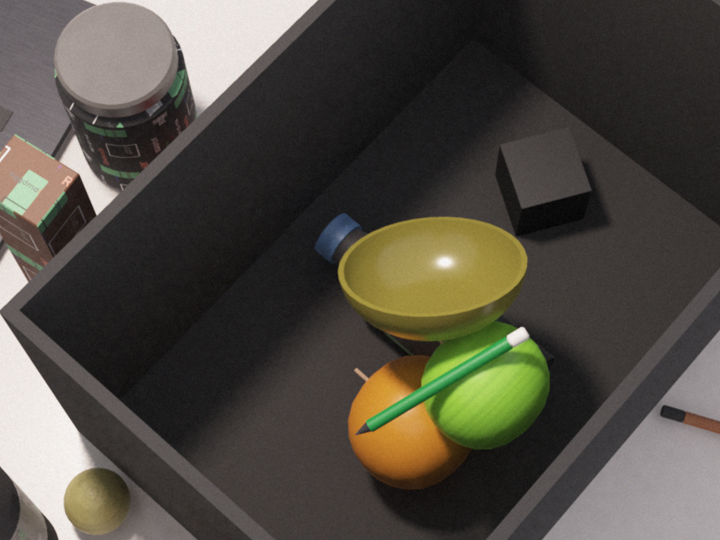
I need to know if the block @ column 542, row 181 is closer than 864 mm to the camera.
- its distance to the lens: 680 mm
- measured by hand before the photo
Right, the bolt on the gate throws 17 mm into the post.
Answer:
Yes
